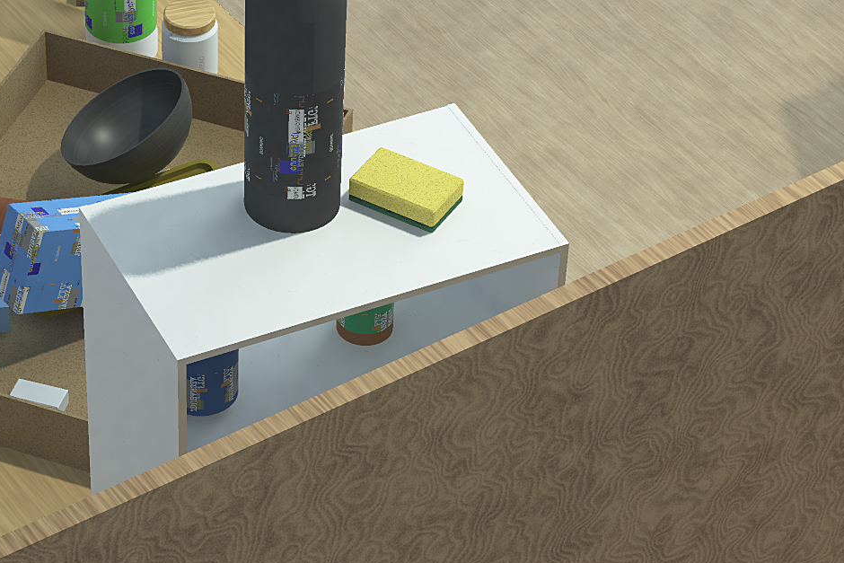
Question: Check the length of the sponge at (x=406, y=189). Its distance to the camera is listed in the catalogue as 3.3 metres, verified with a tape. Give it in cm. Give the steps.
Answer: Depth ≈ 330.0 cm (as stated)
Edge pixels: (358, 170), (454, 209)
Span in pixels = sqrt((454 - 358)^2 + (209 - 170)^2) = 104 px
Focal length ≈ 3010 px
Physical span = depth * span in pixels / focal length = 330.0 * 104 / 3010 = 11.4 cm
